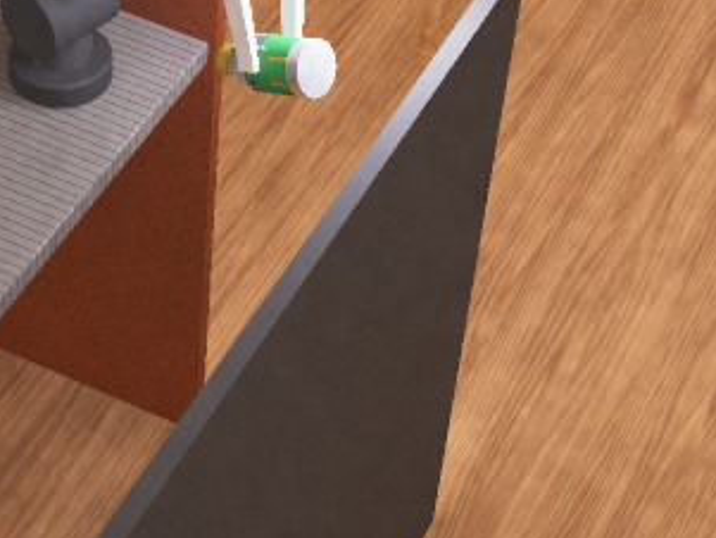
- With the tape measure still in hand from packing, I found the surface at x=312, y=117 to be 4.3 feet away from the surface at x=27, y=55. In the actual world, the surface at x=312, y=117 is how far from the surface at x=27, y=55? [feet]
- 4.3 feet
